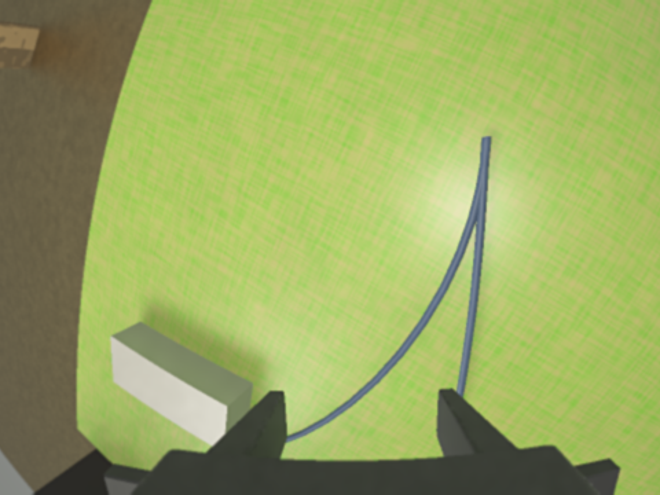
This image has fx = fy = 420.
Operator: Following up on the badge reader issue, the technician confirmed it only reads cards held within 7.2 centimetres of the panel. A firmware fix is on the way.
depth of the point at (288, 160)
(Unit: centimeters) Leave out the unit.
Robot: 28
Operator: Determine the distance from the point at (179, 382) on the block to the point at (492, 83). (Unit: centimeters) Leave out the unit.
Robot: 32
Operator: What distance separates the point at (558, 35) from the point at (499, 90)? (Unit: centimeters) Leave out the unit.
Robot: 5
